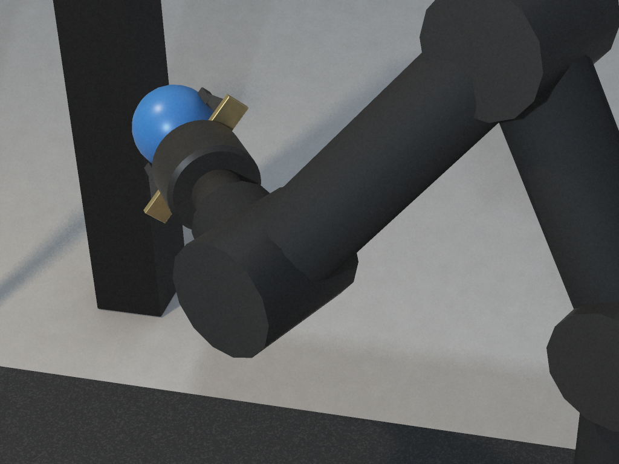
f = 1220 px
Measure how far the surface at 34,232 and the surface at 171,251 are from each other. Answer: The distance is about 44.1 centimetres.
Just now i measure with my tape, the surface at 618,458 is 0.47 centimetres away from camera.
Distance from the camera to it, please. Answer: 0.47 centimetres can't be right. It looks like about 81.8 centimetres.
